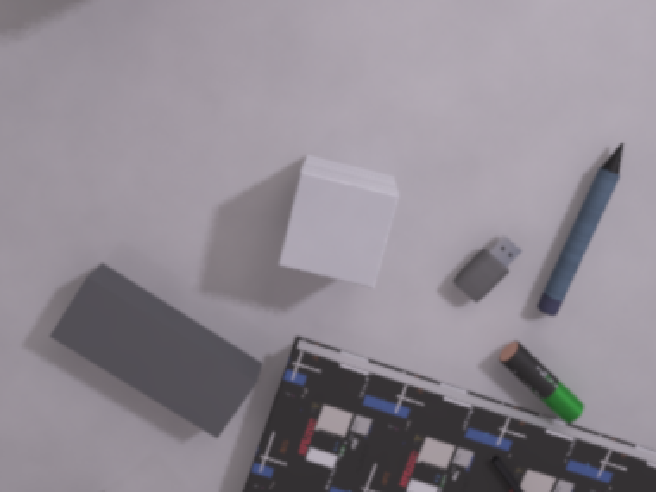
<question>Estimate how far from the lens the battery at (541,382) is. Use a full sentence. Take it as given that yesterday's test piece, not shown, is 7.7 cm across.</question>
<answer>The z-distance from the camera to the battery at (541,382) is 37.7 cm.</answer>
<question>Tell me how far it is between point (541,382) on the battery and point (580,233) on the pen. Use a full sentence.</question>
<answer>Point (541,382) on the battery and point (580,233) on the pen are 8 cm apart.</answer>
